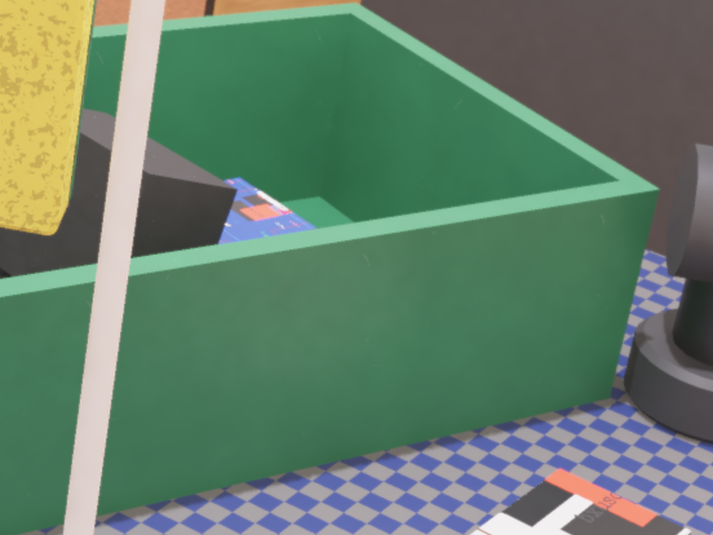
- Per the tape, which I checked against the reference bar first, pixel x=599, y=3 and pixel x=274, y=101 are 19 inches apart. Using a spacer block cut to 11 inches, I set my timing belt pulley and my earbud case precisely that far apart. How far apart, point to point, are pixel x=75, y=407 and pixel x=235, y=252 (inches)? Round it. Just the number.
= 4
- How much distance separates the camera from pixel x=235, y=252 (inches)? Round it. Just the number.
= 40
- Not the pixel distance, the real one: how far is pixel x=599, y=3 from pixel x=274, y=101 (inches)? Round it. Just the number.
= 19
